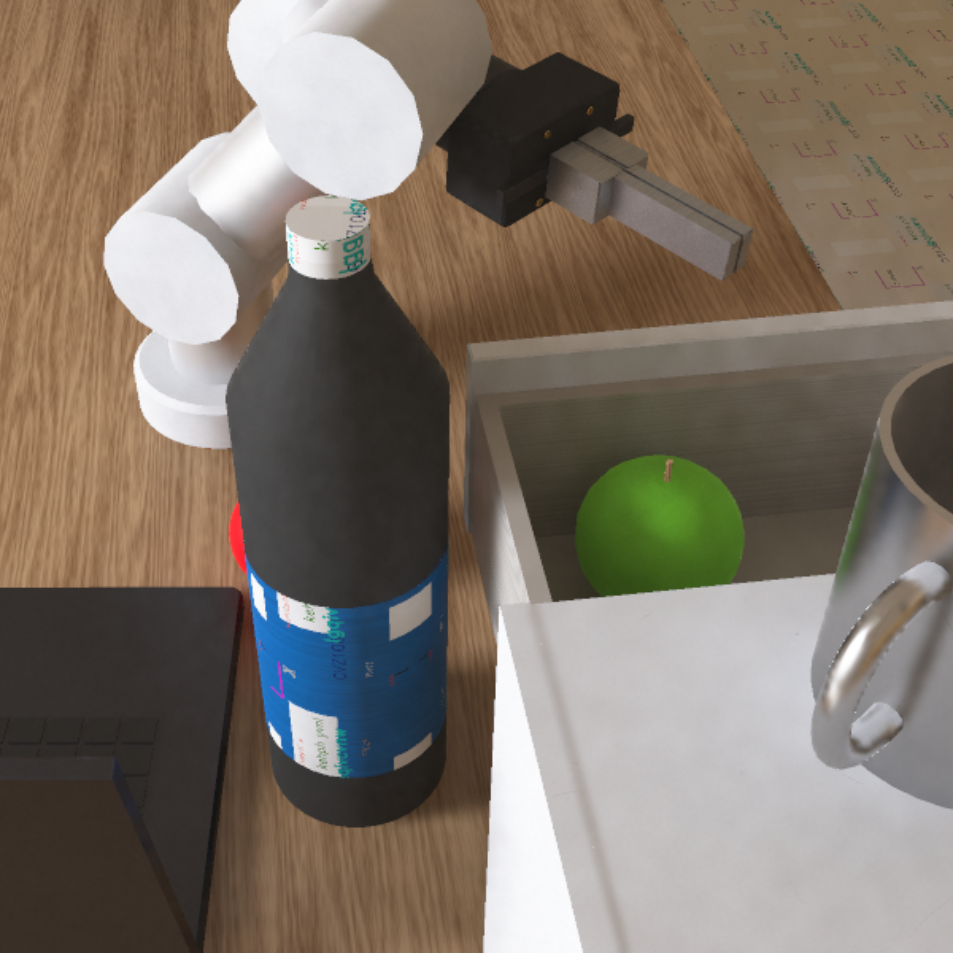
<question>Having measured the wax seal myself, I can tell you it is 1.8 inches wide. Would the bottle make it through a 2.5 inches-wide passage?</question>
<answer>No</answer>
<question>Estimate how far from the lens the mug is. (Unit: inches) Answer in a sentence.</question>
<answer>The depth is 13.7 inches.</answer>
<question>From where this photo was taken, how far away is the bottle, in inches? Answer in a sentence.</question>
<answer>It's roughly 21.3 inches from the lens.</answer>
